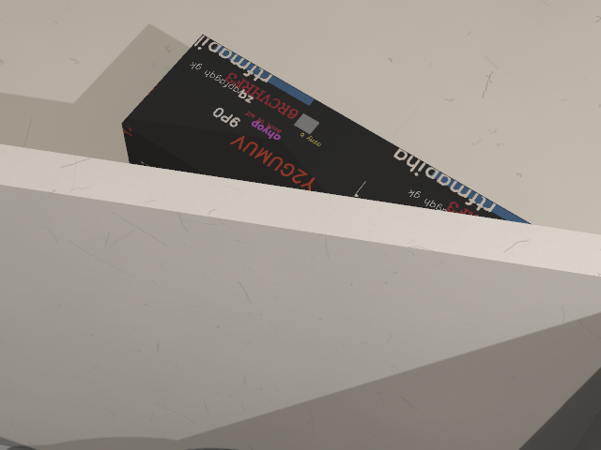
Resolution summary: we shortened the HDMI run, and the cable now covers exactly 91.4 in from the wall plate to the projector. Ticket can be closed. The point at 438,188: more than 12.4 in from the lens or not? yes
